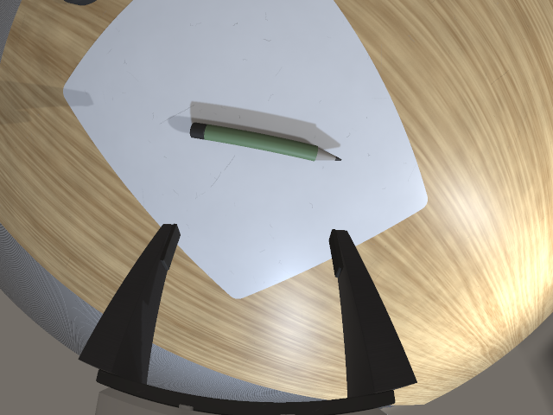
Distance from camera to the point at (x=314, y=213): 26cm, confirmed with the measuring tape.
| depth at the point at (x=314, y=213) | 26cm |
